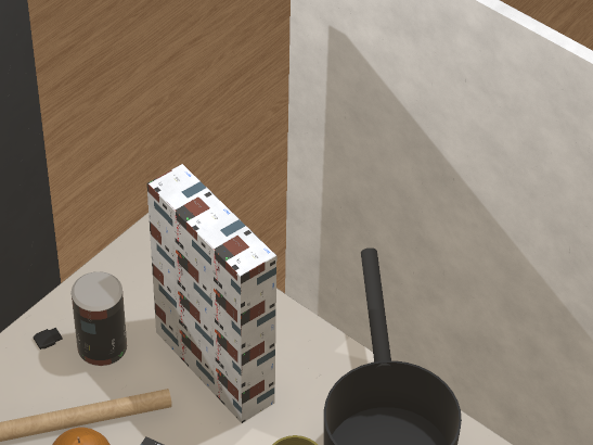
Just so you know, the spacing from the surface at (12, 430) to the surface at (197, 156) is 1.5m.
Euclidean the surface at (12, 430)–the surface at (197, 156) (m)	1.5
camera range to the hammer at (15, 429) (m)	2.16
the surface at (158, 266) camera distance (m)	2.18
